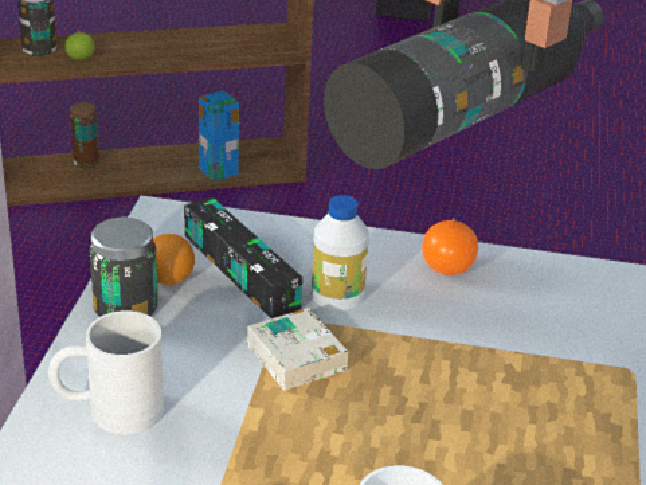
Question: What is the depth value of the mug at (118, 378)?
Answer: The depth is 1149 millimetres.

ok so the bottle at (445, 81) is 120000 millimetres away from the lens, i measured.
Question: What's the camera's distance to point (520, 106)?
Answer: The depth is 3356 millimetres.

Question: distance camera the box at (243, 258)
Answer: The camera is 1360 millimetres from the box at (243, 258).

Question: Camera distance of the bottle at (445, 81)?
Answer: About 999 millimetres, going by the photo. Is 120000 millimetres a typo?

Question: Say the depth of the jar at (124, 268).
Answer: Roughly 1279 millimetres.

